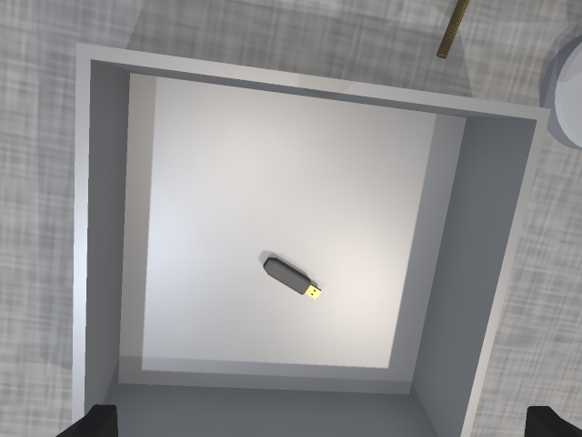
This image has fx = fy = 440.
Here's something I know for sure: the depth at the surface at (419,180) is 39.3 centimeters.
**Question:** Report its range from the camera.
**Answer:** 39.3 centimeters

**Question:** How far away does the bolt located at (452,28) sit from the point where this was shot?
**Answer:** 35.7 centimeters

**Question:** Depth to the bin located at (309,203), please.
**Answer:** 38.6 centimeters

